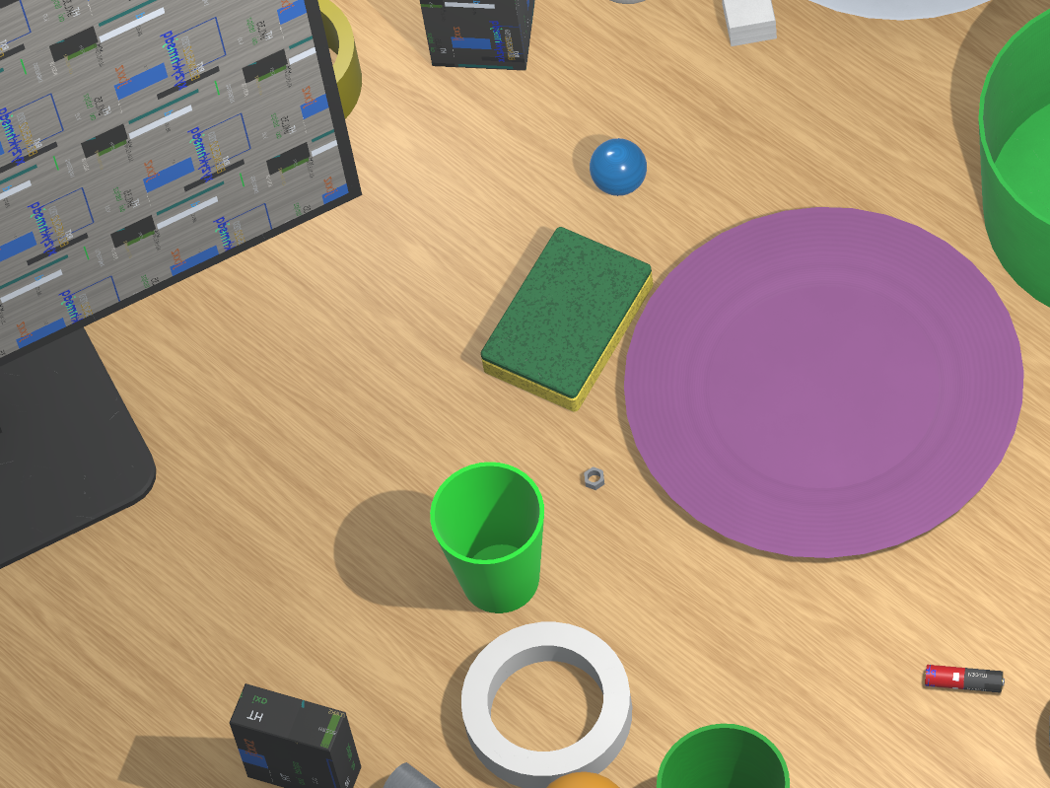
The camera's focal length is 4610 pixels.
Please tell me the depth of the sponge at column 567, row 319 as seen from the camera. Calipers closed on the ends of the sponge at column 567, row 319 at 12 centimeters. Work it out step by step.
Physical span = 12.0 cm (given)
Edge pixels: (524, 390), (609, 248)
Span in pixels = √((609 − 524)² + (390 − 248)²) = 165 px
Depth = focal length × physical span / span in pixels = 4610 × 12.0 / 165 = 335.3 cm
